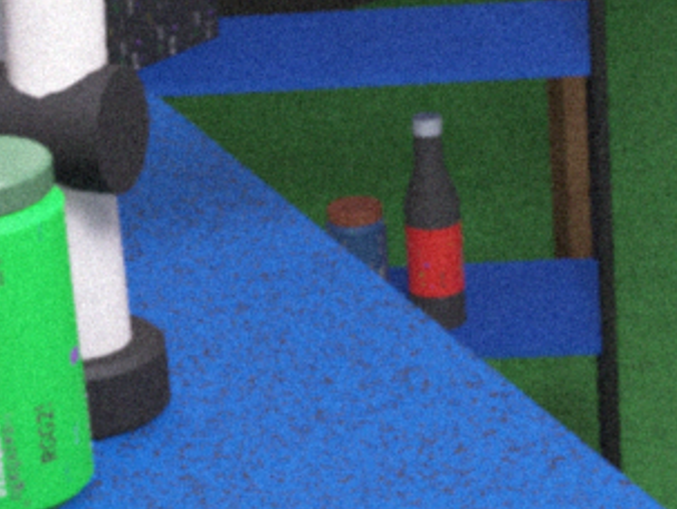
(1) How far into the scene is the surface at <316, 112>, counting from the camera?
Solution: The distance between the lens and the surface at <316, 112> is 440.3 cm.
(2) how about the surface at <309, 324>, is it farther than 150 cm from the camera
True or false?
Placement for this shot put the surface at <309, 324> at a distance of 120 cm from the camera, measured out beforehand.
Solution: false
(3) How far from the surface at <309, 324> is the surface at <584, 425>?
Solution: In the real scene, the surface at <584, 425> and the surface at <309, 324> are separated by 195.8 cm, point to point.
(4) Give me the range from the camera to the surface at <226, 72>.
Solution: The surface at <226, 72> sits 252.2 cm from the camera.
